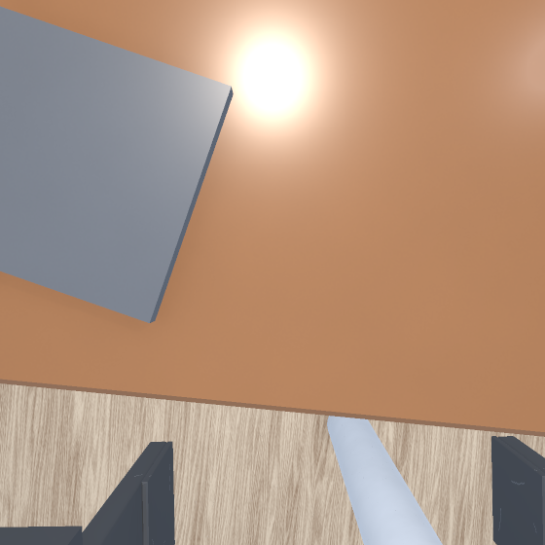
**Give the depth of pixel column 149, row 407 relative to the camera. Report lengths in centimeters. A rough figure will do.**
It's roughly 111 centimeters from the lens.

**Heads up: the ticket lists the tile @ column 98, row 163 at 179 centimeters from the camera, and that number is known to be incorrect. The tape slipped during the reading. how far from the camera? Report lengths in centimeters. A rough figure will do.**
I'd say 15 centimeters.

